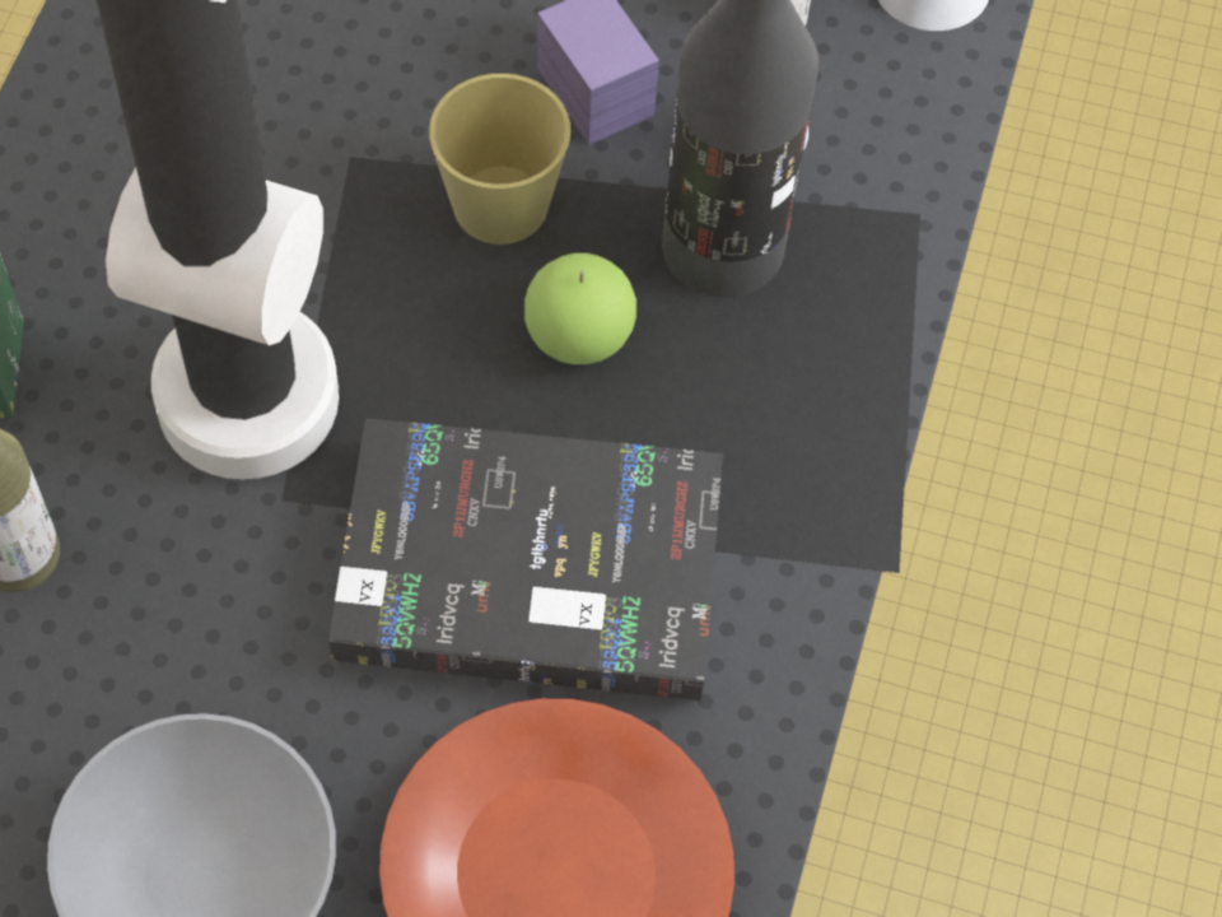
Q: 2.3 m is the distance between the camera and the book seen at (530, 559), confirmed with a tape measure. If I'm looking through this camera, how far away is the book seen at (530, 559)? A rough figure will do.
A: 2.3 m
